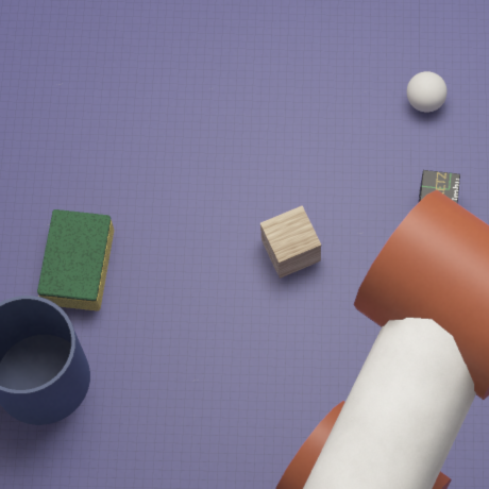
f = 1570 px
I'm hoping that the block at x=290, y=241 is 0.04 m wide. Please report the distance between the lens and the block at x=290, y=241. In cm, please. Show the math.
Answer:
True size ~ 4.9 cm
Edges: (266, 252), (313, 232)
Apparent size = sqrt((313 - 266)**2 + (252 - 232)**2) = 51 px
Distance from the camera = focal length * true size / apparent size = 1570 * 4.9 / 51 = 150.8 cm
